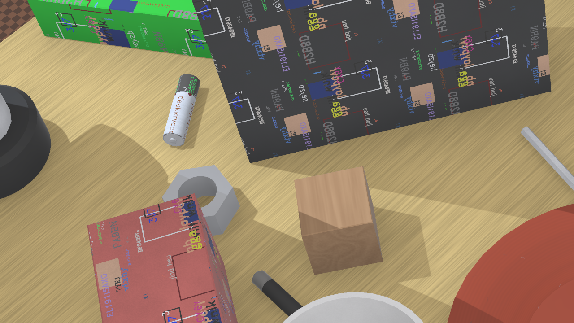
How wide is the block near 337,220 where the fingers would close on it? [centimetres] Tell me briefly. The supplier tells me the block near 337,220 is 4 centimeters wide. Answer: 4 centimeters
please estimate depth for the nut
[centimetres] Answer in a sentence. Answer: The depth is 81 centimeters.
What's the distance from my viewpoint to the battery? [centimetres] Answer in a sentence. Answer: That's 84 centimeters.
